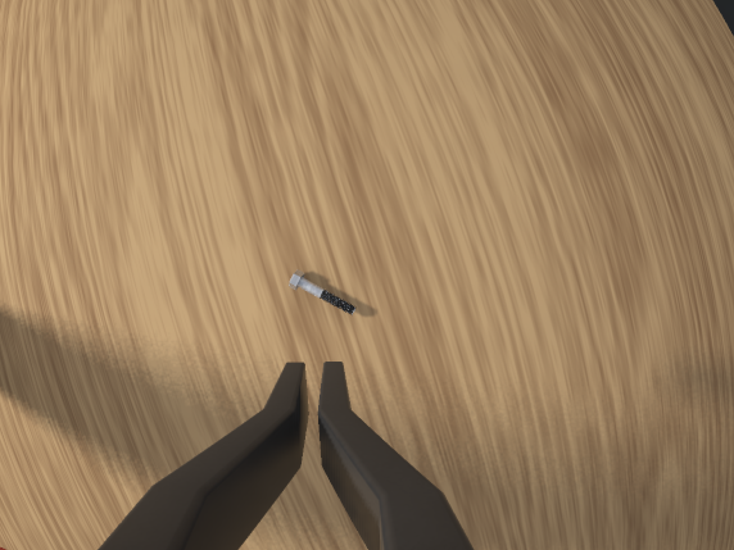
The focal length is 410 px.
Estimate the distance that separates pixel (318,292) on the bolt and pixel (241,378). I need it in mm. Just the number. 70
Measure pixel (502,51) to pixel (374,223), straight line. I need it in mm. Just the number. 138
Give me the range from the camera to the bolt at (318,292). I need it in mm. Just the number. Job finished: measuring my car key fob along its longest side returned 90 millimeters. 216
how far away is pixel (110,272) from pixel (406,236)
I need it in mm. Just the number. 190
